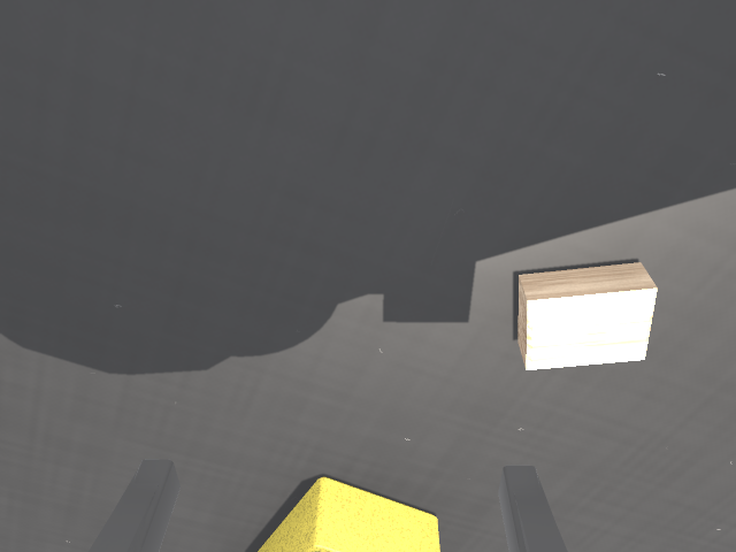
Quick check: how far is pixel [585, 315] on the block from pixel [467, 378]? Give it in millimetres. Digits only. 57
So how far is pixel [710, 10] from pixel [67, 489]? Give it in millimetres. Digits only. 301
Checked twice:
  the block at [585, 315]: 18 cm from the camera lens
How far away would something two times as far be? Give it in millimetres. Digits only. 360
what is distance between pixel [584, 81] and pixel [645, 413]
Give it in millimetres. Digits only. 137
